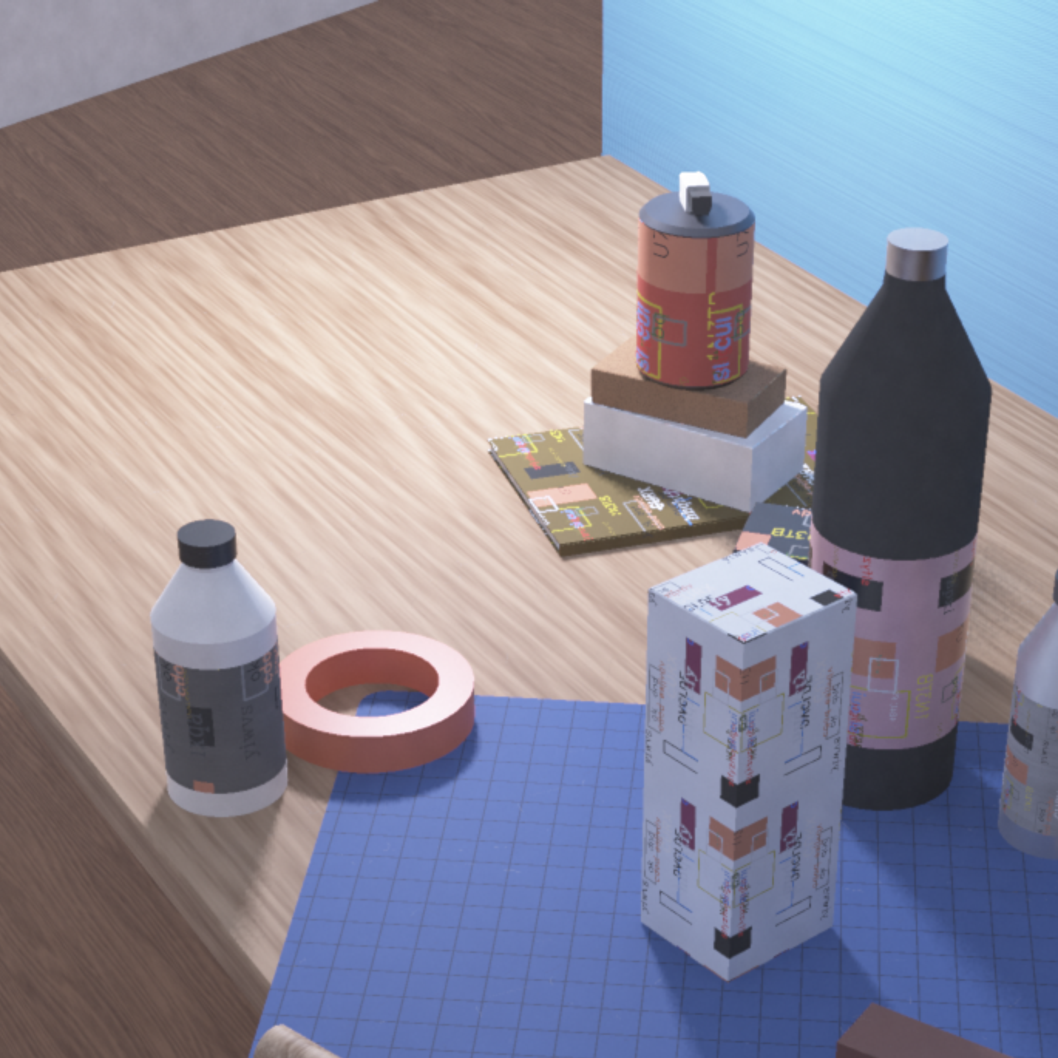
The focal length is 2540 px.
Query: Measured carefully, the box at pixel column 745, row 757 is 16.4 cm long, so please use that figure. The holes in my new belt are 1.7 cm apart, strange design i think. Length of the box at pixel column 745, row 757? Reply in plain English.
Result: The overall length of the box at pixel column 745, row 757 works out to 16.4 cm.
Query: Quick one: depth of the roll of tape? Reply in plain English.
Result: Seen from the camera, the roll of tape lies at a depth of 107.4 cm.
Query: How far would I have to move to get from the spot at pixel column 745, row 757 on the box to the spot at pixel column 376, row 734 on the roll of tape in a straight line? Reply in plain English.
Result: The distance from the spot at pixel column 745, row 757 on the box to the spot at pixel column 376, row 734 on the roll of tape is 22.1 cm.
